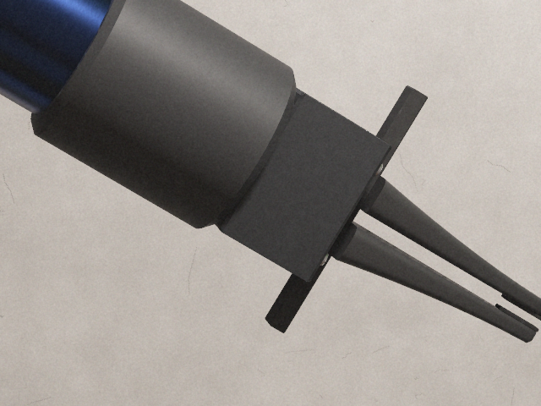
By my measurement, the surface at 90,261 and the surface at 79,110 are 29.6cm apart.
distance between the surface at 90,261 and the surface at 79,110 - 29.6cm
